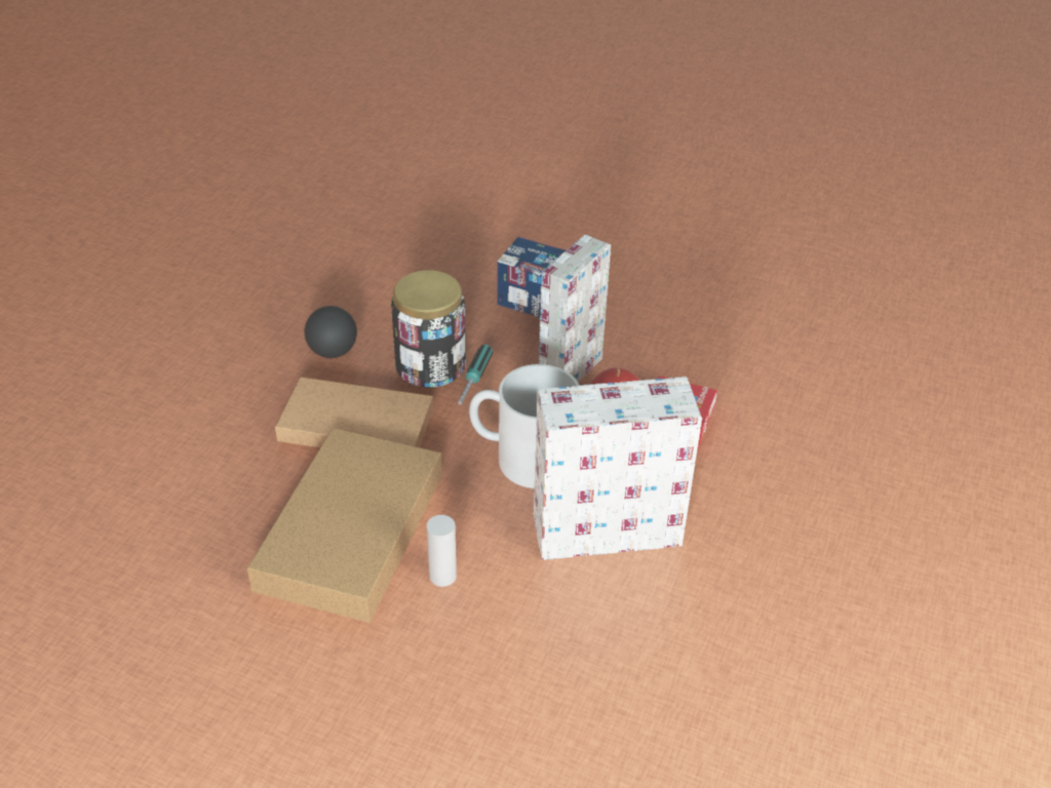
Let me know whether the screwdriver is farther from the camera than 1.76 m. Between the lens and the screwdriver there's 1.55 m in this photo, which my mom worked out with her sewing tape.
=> Nope.
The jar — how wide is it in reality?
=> Roughly 0.09 m.
